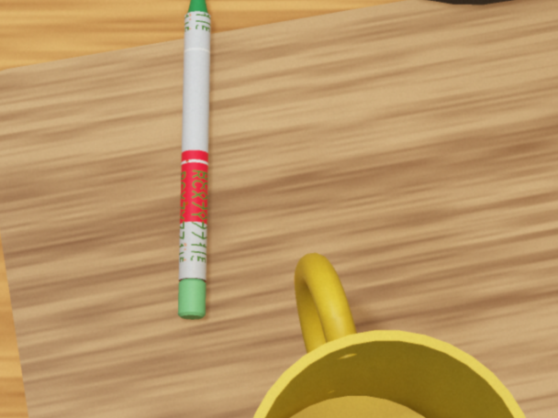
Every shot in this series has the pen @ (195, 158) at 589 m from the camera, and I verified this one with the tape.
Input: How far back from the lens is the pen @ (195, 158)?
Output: That 589 m doesn't fit this picture. I'd estimate 589 mm.
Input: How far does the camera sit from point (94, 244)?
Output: 589 mm.
